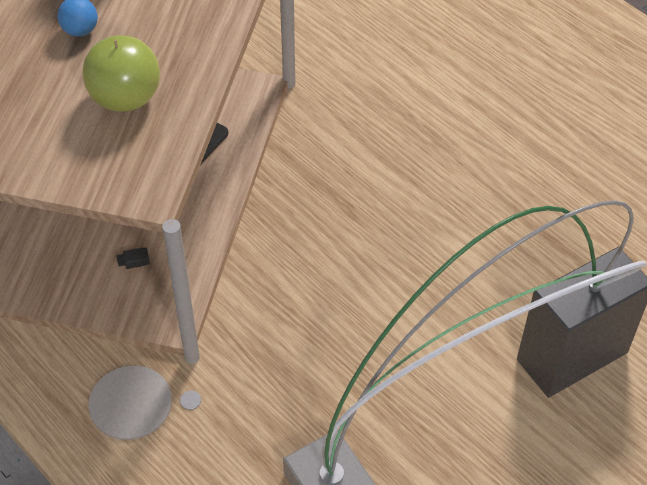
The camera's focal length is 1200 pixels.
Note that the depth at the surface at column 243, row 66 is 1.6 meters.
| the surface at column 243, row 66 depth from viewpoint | 1.6 meters |
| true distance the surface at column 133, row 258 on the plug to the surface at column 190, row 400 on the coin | 0.19 meters |
